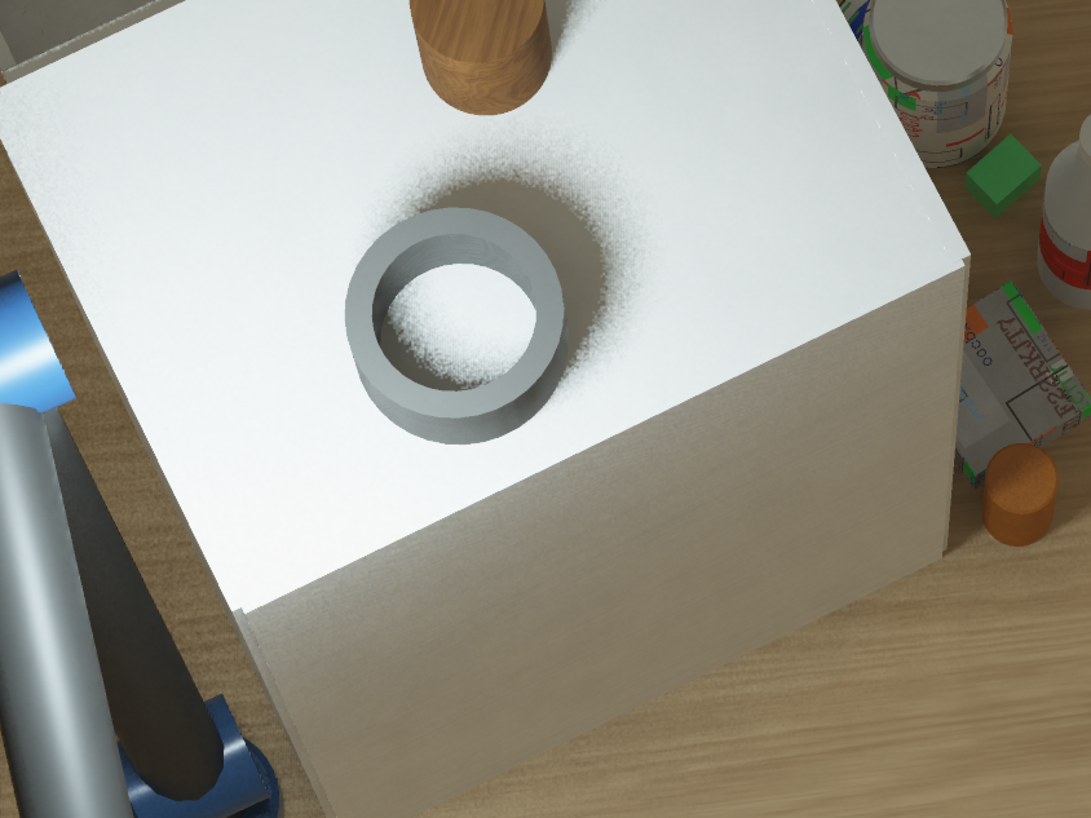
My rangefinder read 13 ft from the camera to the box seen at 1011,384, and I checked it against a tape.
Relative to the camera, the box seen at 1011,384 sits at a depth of 13 ft.
